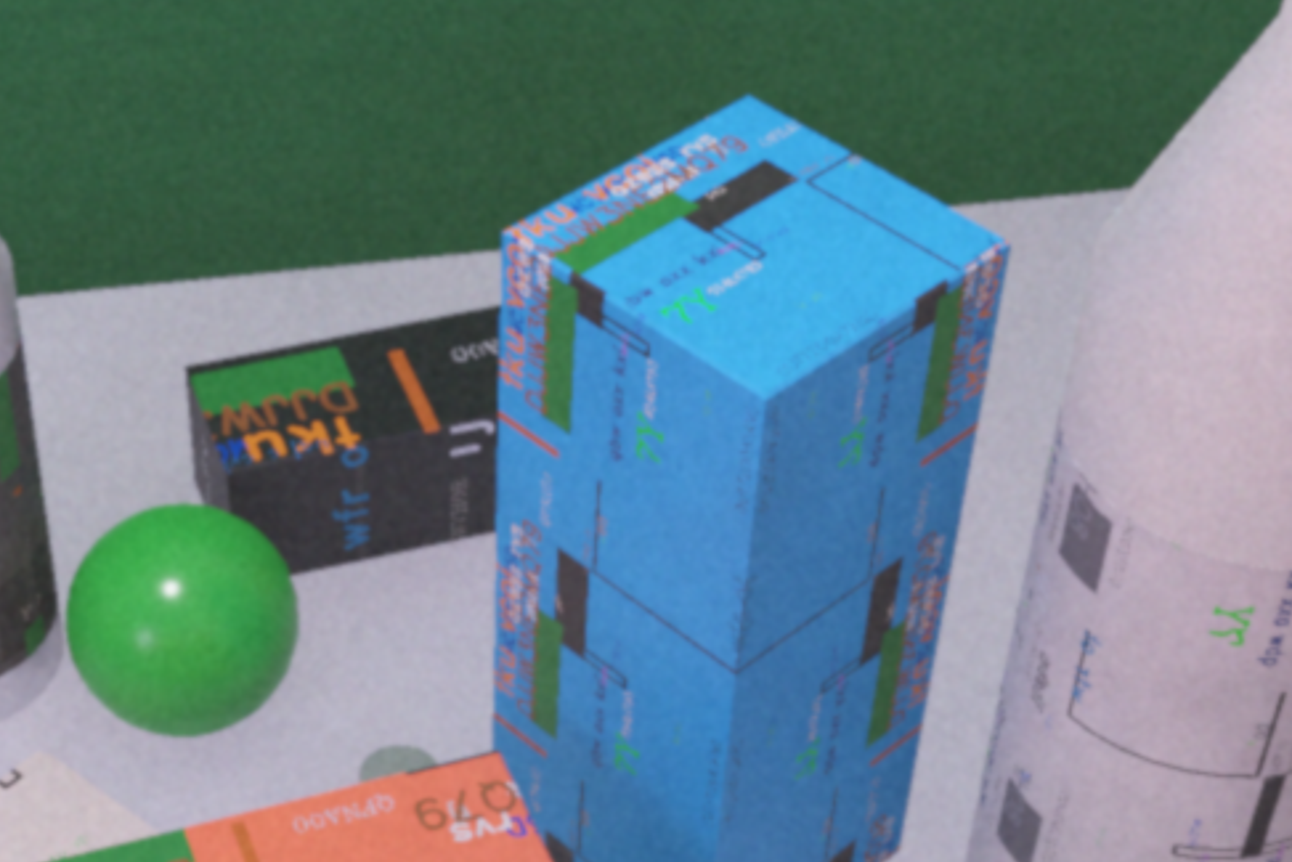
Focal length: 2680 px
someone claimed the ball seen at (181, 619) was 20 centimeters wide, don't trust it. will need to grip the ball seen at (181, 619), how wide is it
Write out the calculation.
Distance ≈ 63.5 cm
Edges: (64, 620), (298, 620)
Size in pixels = 298 − 64 = 234 px
True size = distance × size in pixels ÷ focal length = 63.5 × 234 ÷ 2680 = 5.5 cm
